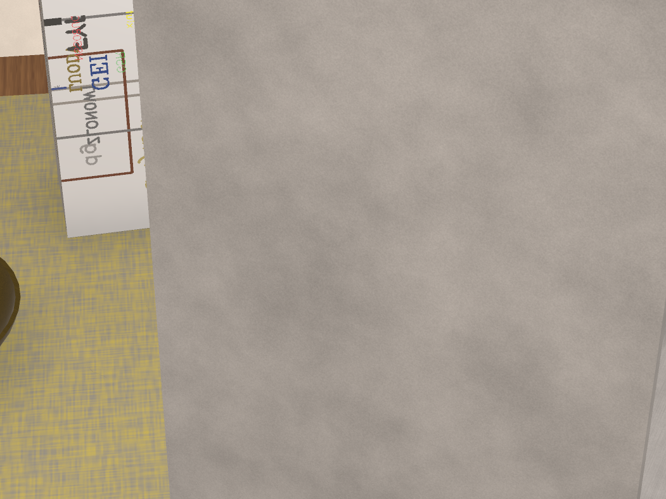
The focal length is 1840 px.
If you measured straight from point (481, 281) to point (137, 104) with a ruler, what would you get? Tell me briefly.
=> The Euclidean distance from point (481, 281) to point (137, 104) measures 0.419 m.
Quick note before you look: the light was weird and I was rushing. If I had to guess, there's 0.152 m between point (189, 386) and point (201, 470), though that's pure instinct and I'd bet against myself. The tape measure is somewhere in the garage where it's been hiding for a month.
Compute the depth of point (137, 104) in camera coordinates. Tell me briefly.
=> Measured from the camera, point (137, 104) is 1.144 m away.
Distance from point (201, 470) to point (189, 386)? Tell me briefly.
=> The direct distance between point (189, 386) and point (201, 470) works out to 0.055 m.
